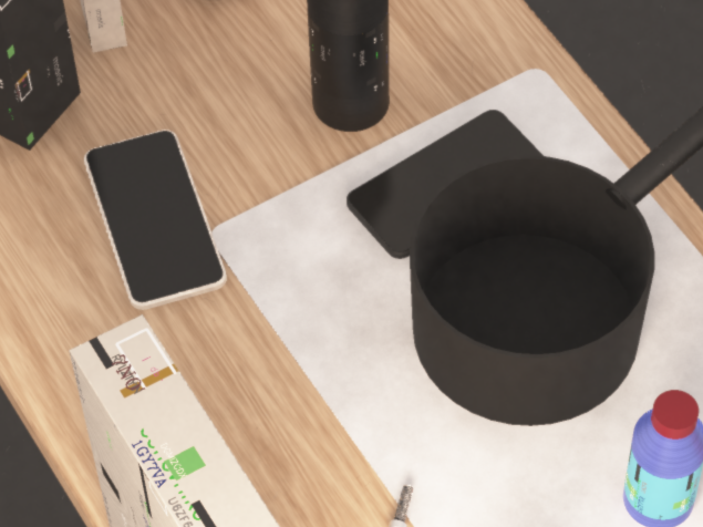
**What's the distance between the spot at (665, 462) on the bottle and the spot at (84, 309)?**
Approx. 0.45m.

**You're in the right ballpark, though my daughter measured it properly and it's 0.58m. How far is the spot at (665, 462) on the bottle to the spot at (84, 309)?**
0.58m.

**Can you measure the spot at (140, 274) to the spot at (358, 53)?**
Approx. 0.29m.

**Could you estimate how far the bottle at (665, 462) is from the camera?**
Approx. 1.92m.

